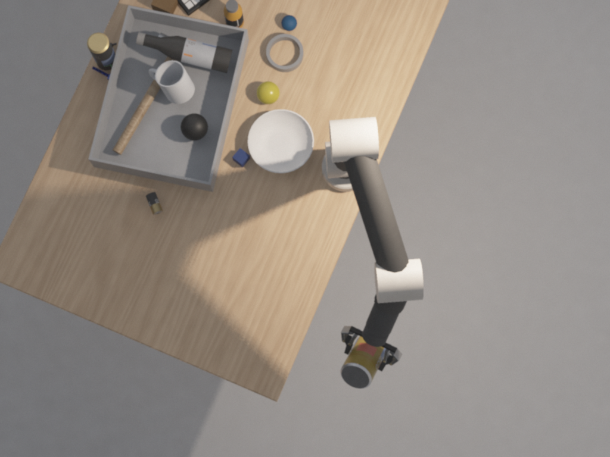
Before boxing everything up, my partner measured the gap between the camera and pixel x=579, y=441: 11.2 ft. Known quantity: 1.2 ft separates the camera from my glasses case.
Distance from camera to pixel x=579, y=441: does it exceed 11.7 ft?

no

